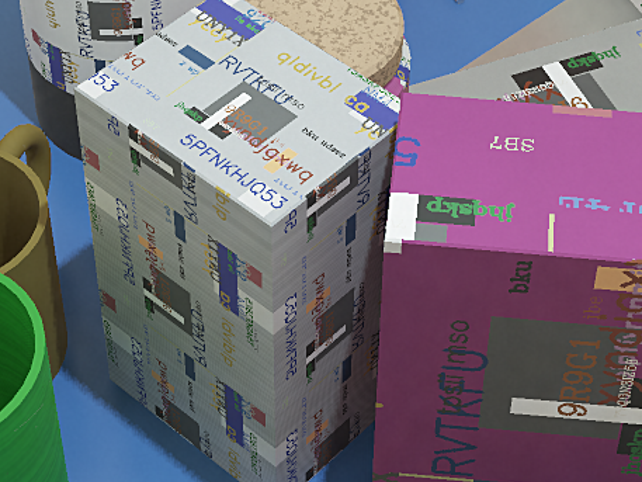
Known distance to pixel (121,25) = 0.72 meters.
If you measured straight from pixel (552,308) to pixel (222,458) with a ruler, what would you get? 0.18 meters
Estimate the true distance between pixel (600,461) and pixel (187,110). 0.18 meters
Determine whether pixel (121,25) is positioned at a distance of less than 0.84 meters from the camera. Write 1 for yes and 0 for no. 1
